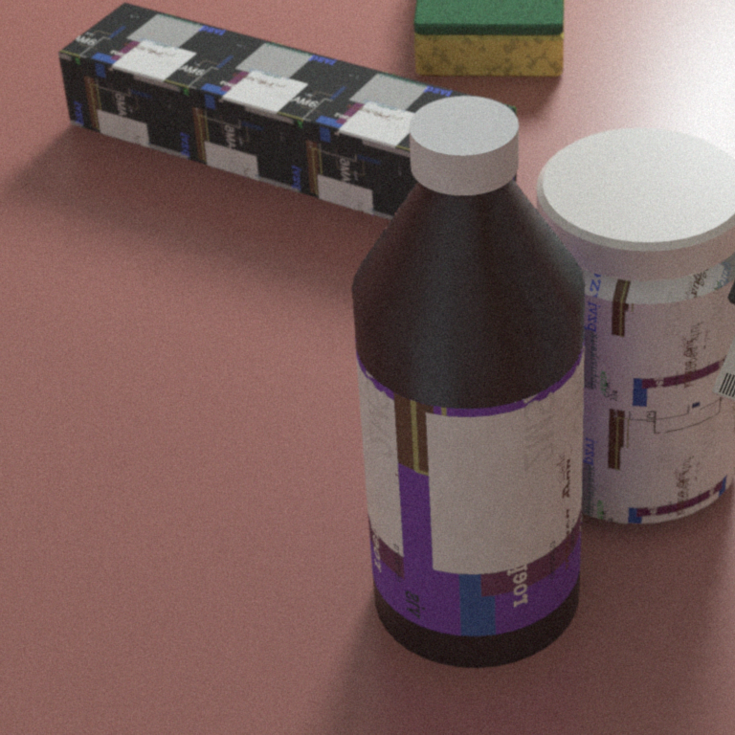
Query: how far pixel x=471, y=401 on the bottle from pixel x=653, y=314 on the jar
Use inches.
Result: 3.3 inches
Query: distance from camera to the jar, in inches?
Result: 24.8 inches
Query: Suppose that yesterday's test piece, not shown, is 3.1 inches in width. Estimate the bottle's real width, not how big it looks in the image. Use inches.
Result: 2.6 inches
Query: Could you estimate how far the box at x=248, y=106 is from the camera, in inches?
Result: 33 inches
